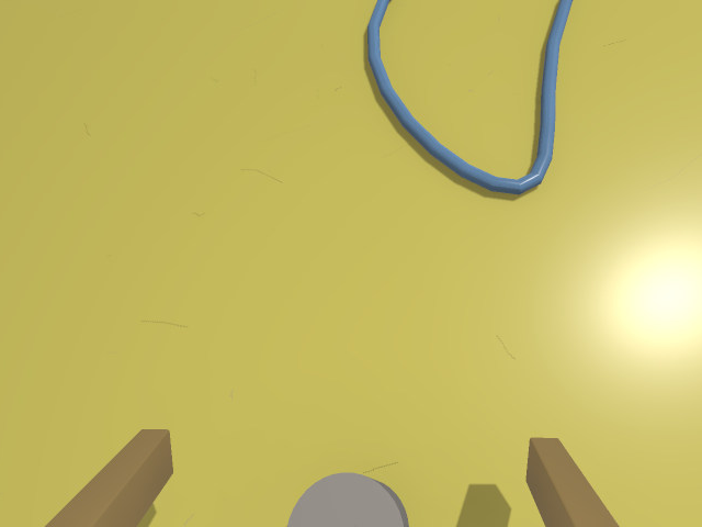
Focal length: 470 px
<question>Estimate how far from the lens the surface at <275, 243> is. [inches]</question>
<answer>Approximately 6.9 in</answer>
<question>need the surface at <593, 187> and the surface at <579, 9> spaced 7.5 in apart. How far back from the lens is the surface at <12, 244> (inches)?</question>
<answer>Approximately 7.5 in</answer>
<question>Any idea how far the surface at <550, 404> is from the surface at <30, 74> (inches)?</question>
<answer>Approximately 10.7 in</answer>
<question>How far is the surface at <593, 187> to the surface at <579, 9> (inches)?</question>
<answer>Approximately 3.9 in</answer>
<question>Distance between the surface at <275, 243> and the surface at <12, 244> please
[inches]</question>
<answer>Approximately 4.1 in</answer>
